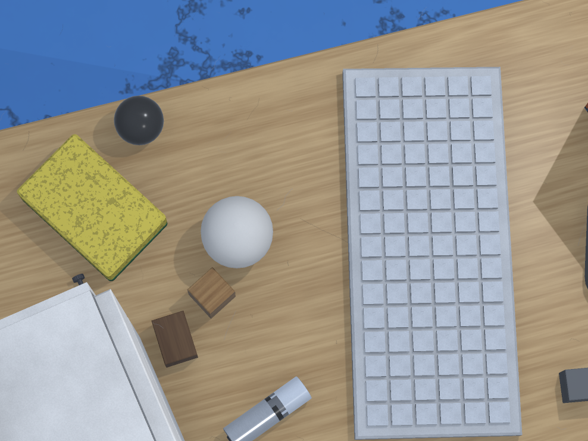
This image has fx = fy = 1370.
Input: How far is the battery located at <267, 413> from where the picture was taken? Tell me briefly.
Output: 105.4 cm.
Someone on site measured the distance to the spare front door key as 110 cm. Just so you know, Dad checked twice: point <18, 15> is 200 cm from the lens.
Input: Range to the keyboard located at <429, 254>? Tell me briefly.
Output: The camera is 109.2 cm from the keyboard located at <429, 254>.
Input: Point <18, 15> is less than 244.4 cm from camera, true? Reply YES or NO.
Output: YES
